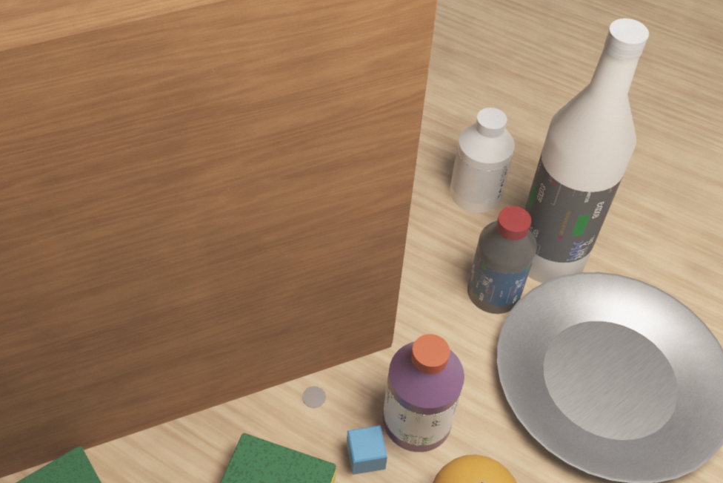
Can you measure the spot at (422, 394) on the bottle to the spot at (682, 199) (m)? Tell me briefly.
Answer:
Estimated: 0.44 metres.
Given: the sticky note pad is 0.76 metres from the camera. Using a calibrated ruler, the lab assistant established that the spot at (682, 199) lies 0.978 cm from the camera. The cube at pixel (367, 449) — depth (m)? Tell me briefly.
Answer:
Estimated at 0.756 metres.
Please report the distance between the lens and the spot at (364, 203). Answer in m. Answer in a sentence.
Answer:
The camera is 0.65 metres from the spot at (364, 203).
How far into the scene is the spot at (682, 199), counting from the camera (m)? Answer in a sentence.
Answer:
That 0.978 cm doesn't fit this picture. I'd estimate 0.978 metres.
